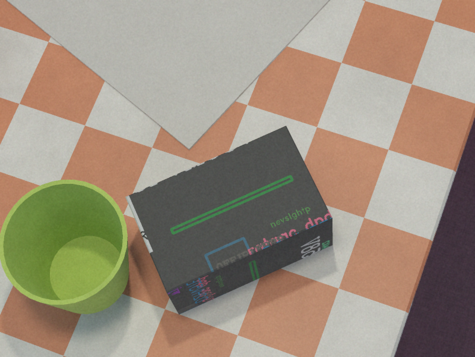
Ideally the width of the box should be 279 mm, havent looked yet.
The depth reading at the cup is 826 mm.
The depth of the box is 760 mm.
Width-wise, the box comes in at 118 mm.
